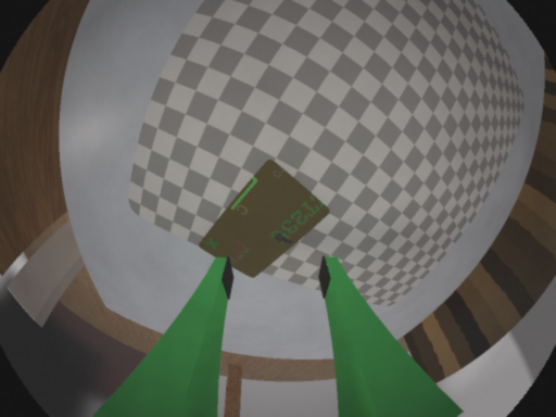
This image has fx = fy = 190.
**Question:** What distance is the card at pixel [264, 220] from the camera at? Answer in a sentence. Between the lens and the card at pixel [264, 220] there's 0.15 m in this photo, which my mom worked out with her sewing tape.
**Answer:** The camera is 0.15 m from the card at pixel [264, 220].

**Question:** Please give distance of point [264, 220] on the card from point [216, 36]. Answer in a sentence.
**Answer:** It comes to 0.14 m.

